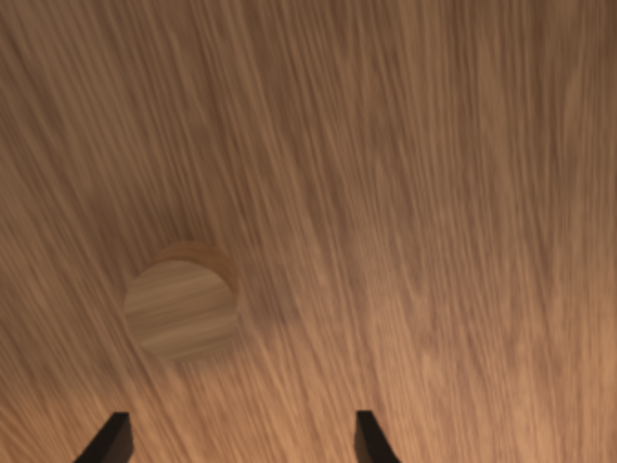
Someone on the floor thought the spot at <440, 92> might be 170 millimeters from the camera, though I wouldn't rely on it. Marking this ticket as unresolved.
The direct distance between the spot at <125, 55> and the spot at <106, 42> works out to 7 millimeters.
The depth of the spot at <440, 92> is 175 millimeters.
